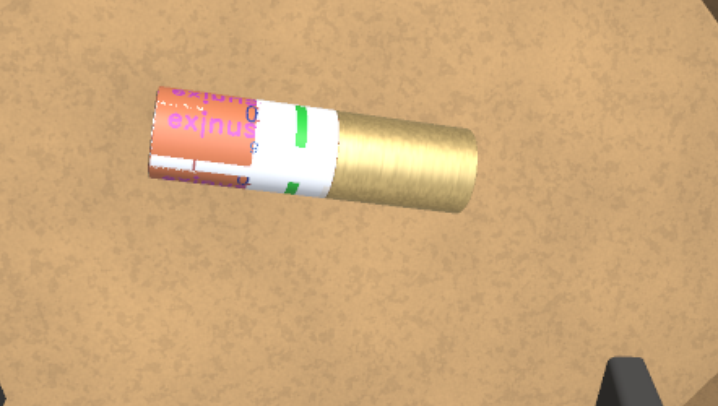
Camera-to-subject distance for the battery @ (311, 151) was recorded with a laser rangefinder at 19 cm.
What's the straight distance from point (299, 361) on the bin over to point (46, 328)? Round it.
7 cm
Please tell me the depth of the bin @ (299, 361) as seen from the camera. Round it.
22 cm
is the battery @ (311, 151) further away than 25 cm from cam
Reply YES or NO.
NO
